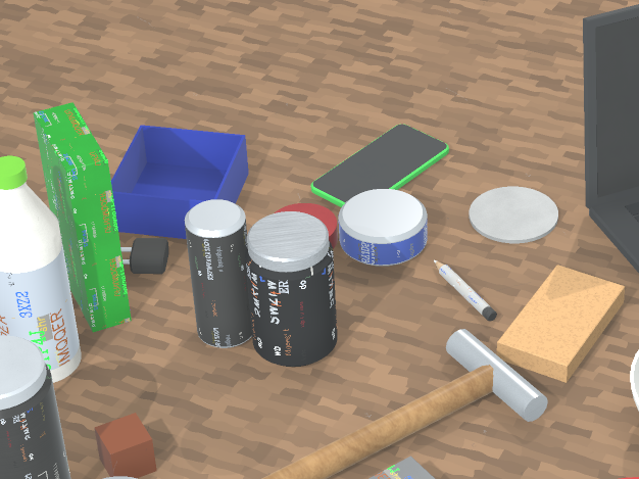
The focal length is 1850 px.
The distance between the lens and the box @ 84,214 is 161 cm.
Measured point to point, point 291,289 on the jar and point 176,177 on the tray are 34 cm apart.
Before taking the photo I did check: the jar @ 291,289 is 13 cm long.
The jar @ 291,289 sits 150 cm from the camera.
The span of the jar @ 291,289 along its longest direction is 13 cm.
